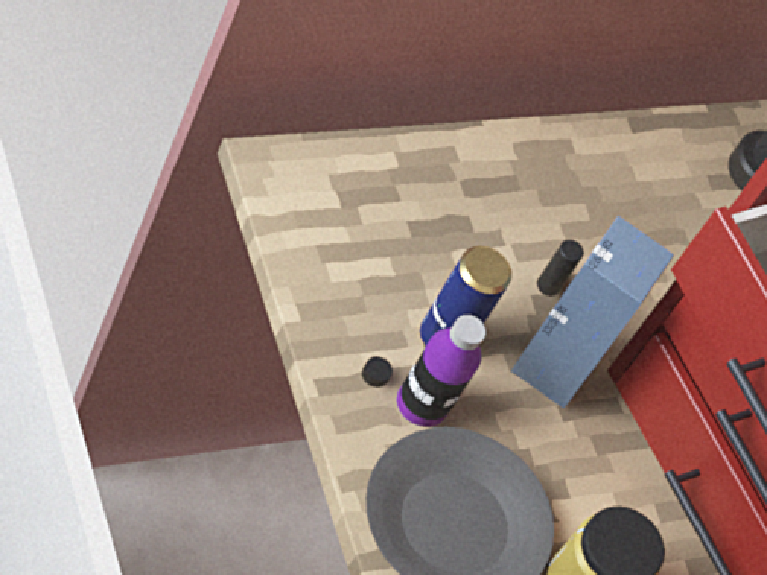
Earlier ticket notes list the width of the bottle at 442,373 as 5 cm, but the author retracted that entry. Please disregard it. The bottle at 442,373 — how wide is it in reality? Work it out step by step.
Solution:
Depth ≈ 225.4 cm
Opposite edges: (420, 355), (466, 384)
Apparent size = √((466 − 420)² + (384 − 355)²) = 54 px
Focal length ≈ 2390 px
Real size = depth × apparent size ÷ focal length = 225.4 × 54 ÷ 2390 = 5.1 cm
